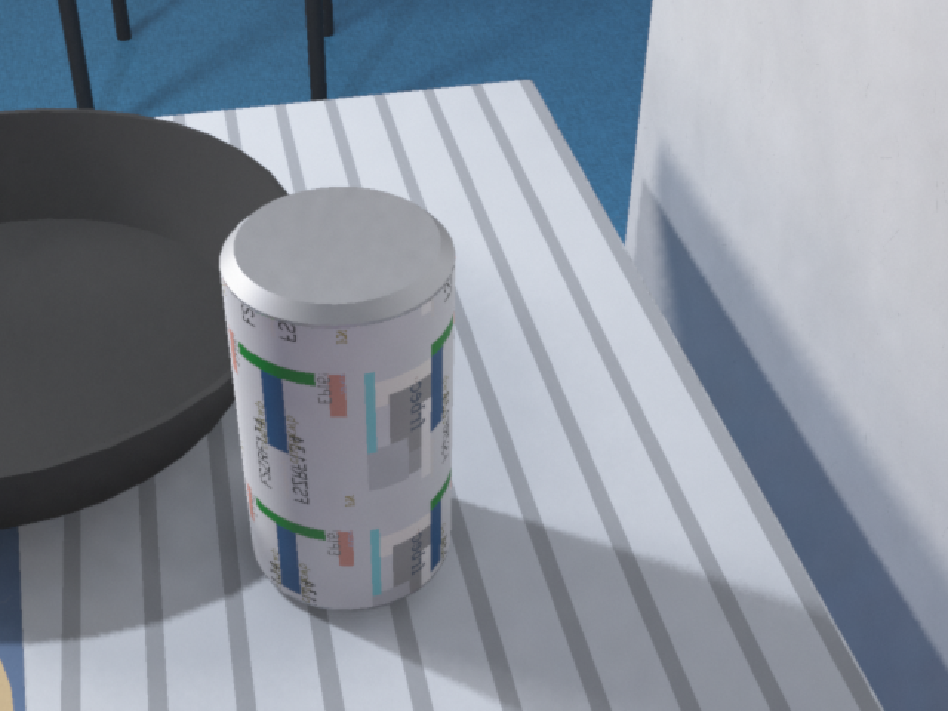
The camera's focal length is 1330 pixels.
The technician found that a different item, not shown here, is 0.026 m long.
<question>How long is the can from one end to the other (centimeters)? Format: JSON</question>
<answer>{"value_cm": 13.2}</answer>
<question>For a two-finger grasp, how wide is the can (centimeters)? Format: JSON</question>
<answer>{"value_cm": 6.3}</answer>
